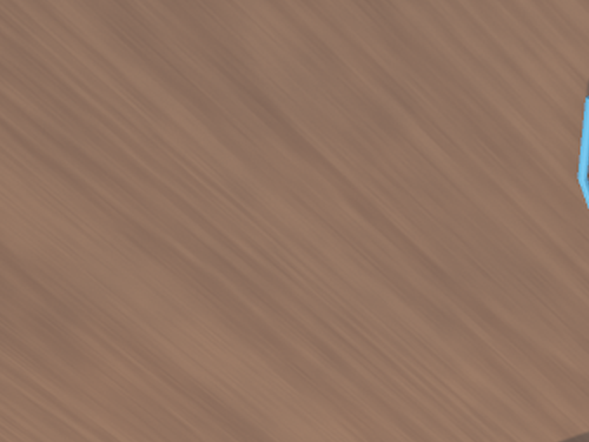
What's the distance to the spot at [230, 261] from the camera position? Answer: ~0.36 m
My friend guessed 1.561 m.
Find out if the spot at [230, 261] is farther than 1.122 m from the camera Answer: no
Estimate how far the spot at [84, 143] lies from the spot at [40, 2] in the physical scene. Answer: ~0.05 m
